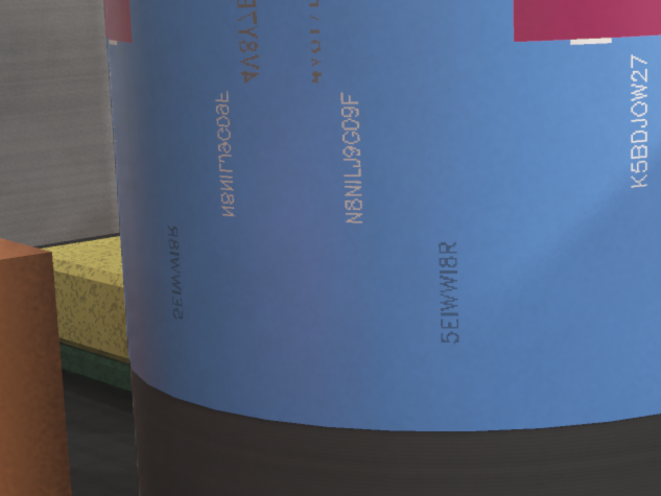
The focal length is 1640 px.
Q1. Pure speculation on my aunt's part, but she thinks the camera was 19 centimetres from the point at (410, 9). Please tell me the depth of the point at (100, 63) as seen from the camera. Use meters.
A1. About 0.67 m.

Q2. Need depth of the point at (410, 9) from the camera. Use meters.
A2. It's roughly 0.165 m from the lens.

